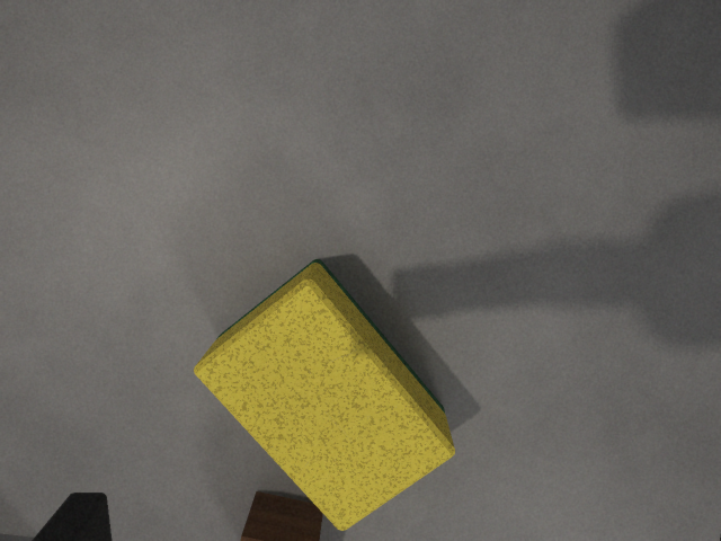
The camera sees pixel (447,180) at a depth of 219 millimeters.
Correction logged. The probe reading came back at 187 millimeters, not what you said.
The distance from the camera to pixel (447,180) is 187 millimeters.
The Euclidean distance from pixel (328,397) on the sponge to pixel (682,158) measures 138 millimeters.
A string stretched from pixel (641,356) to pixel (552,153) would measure 80 millimeters.
